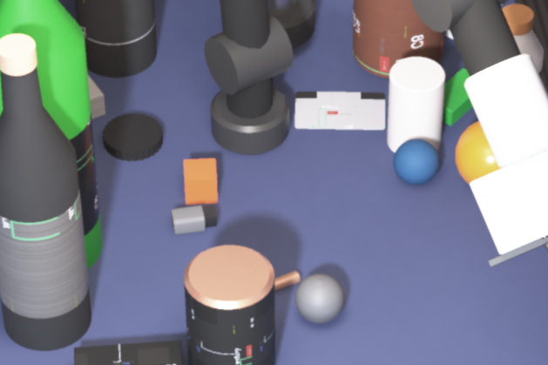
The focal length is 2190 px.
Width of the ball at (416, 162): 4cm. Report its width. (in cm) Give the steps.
Actual size = 4.0 cm (your figure)
Answer: 4.0 cm
